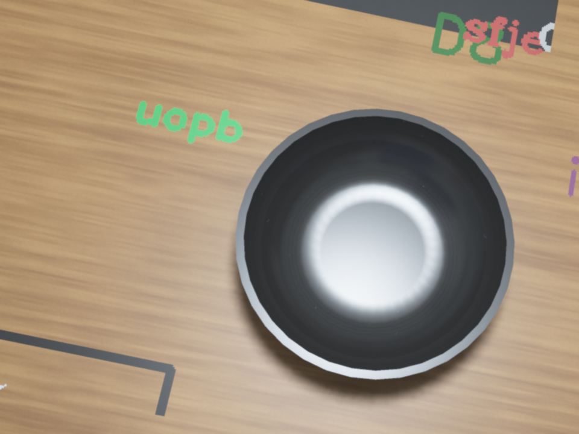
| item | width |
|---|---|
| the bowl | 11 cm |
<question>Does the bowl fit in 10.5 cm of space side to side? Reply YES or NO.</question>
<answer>NO</answer>
